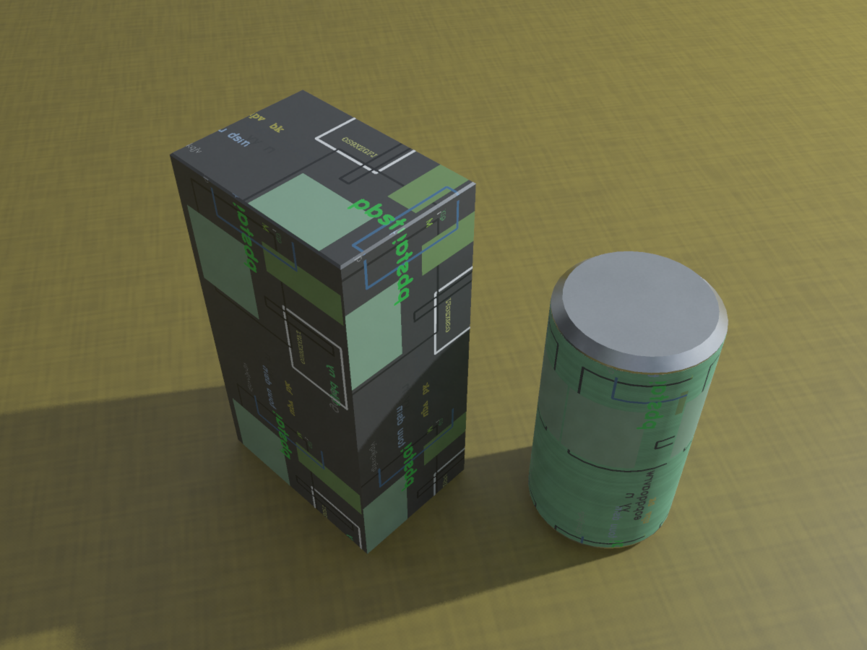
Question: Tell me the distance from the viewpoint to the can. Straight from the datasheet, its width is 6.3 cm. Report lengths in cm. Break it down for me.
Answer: Actual size = 6.3 cm (from the question)
Endpoints: (541, 374), (696, 424)
Size in pixels = sqrt((696 - 541)^2 + (424 - 374)^2) = 163 px
Focal length: about 900 px
Depth = focal length * actual size / size in pixels = 900 * 6.3 / 163 = 34.8 cm
